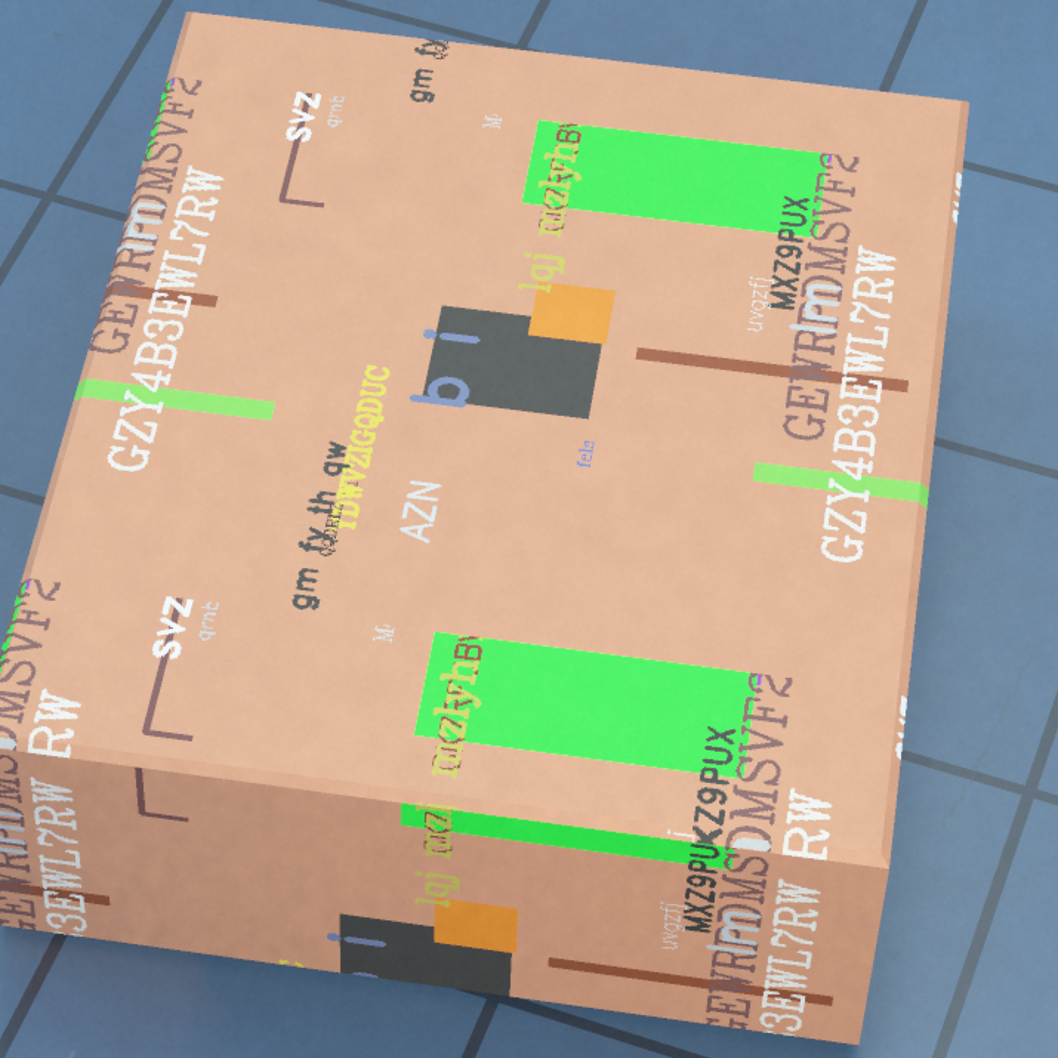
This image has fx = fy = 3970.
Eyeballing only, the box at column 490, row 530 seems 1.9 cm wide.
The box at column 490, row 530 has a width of 7.3 cm.
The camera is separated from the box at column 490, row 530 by 33.2 cm.
